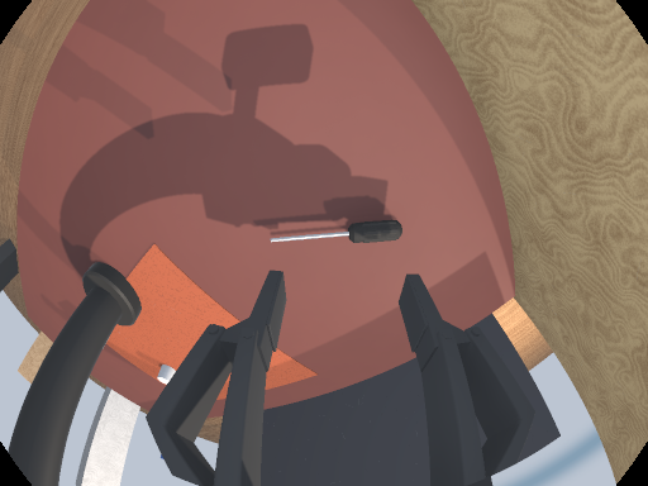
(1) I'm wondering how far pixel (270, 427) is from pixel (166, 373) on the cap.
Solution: 0.599 metres
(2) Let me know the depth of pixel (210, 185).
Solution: 0.161 metres
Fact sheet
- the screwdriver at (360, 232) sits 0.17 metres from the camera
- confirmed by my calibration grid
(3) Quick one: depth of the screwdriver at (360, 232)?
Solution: 0.17 metres
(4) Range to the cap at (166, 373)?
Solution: 0.278 metres
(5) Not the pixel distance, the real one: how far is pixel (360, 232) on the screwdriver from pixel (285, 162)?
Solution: 0.073 metres
